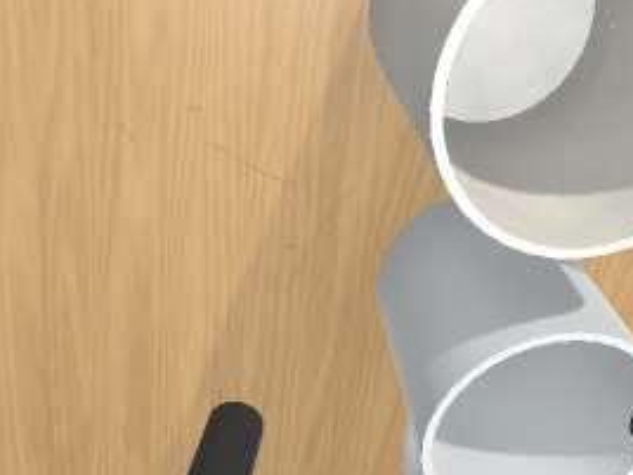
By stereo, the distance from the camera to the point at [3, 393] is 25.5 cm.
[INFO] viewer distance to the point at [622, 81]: 18.1 cm
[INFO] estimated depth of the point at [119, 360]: 25.2 cm
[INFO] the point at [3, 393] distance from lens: 25.5 cm
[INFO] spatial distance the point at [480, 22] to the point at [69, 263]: 14.6 cm
